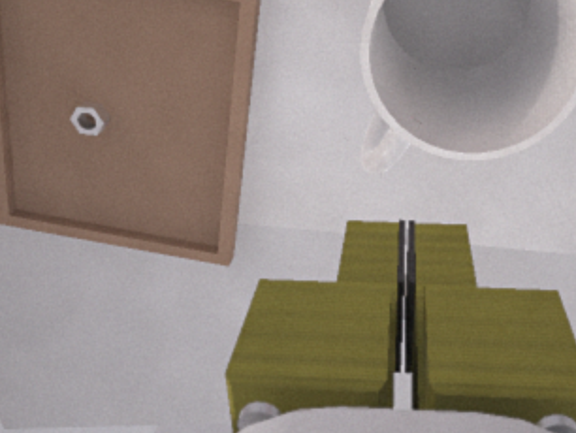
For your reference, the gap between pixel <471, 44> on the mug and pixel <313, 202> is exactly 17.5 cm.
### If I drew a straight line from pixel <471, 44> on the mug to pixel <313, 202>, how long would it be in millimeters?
175 millimeters

